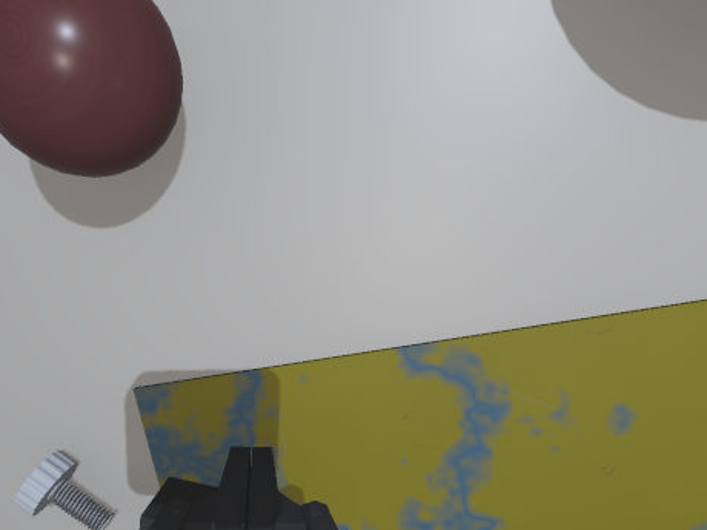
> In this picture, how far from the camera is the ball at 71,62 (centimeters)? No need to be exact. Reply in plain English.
In camera coordinates, the ball at 71,62 has a depth of 10 cm.
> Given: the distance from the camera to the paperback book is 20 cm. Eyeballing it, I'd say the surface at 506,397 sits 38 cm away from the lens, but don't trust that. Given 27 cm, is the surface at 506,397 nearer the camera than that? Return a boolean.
true
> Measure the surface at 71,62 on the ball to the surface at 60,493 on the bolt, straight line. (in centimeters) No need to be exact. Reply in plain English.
The surface at 71,62 on the ball and the surface at 60,493 on the bolt are 15 cm apart.
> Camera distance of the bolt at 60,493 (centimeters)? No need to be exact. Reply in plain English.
Relative to the camera, the bolt at 60,493 sits at a depth of 15 cm.
